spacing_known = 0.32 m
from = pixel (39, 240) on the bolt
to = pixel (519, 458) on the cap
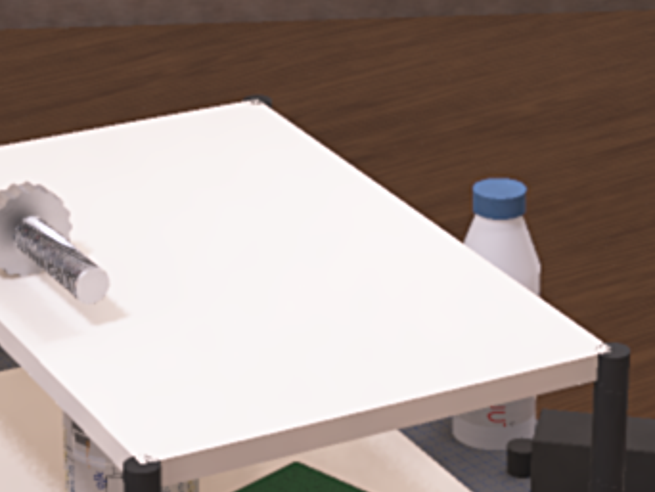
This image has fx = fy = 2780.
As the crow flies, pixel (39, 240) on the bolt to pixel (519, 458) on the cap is 0.32 m.
